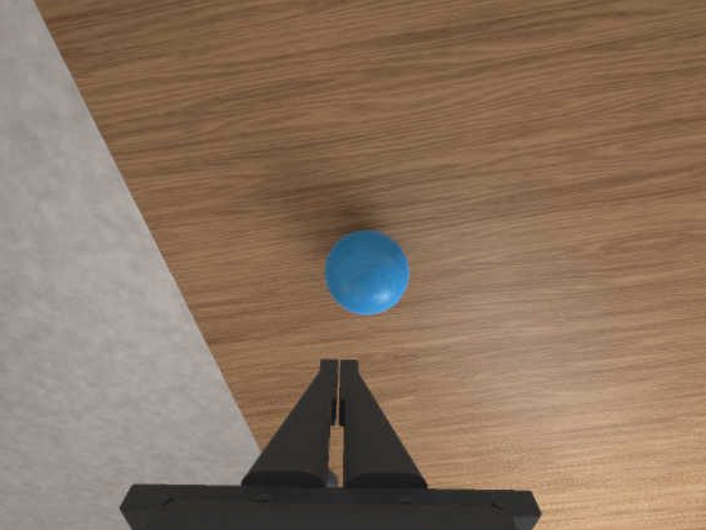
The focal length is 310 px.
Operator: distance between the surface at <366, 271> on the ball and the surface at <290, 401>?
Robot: From the surface at <366, 271> on the ball to the surface at <290, 401> it is 241 mm.
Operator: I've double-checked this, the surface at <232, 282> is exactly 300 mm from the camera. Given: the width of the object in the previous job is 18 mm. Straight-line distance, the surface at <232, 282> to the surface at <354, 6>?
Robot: The surface at <232, 282> and the surface at <354, 6> are 244 mm apart.
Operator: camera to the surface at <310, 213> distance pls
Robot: The surface at <310, 213> sits 268 mm from the camera.
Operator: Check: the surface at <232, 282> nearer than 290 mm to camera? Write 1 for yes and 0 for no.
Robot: 0
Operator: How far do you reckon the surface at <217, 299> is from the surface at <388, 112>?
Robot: The direct distance between the surface at <217, 299> and the surface at <388, 112> works out to 237 mm.
